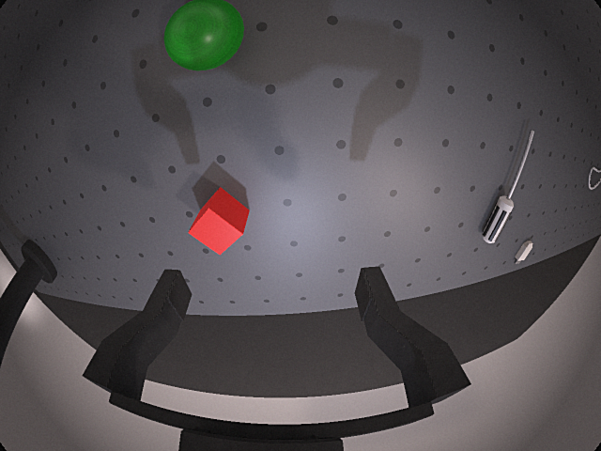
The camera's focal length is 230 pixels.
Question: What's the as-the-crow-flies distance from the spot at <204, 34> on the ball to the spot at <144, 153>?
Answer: about 109 mm

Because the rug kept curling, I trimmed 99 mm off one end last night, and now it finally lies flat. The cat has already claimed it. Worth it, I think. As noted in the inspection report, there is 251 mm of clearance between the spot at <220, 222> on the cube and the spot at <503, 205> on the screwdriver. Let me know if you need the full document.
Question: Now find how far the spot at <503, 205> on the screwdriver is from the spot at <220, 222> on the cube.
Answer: 251 mm

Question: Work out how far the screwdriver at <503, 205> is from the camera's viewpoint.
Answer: about 161 mm

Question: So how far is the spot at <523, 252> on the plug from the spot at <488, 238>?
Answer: about 123 mm

